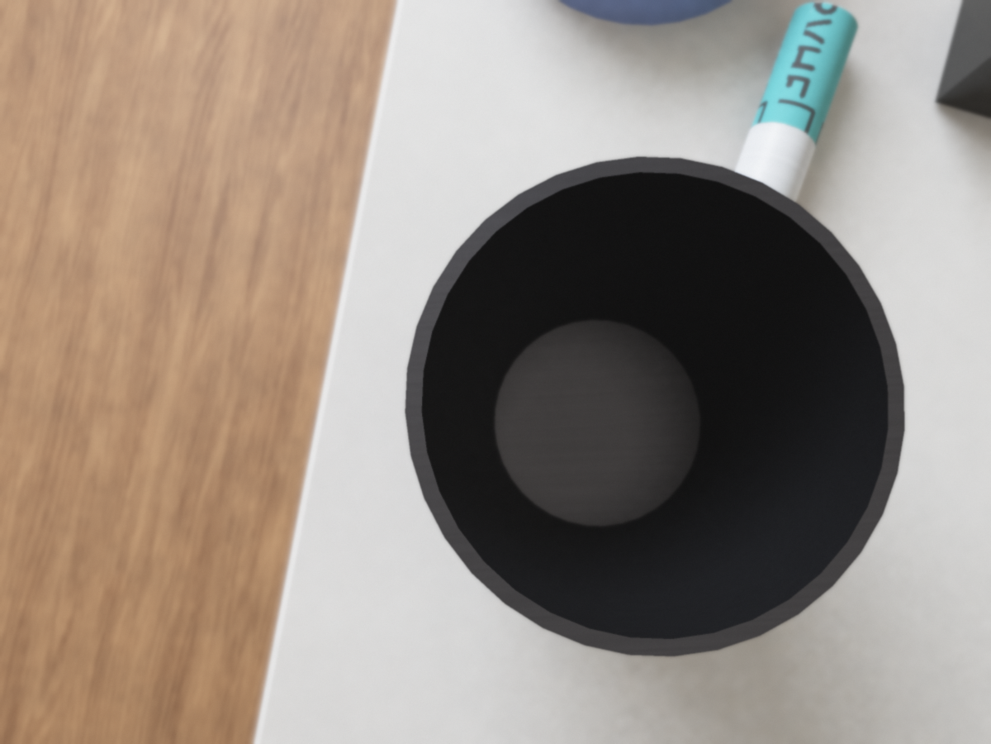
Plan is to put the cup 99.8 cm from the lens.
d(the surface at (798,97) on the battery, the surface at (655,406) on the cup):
9.2 cm.
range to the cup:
24.5 cm.
